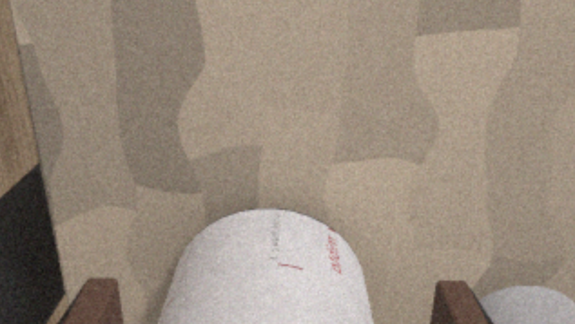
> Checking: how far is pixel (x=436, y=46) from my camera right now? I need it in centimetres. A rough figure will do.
16
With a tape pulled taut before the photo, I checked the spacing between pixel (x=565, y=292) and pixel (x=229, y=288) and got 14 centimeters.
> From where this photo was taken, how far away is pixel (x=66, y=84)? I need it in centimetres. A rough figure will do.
17
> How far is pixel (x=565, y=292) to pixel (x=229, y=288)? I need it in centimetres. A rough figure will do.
14
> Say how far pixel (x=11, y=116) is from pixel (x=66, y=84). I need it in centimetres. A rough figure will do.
107
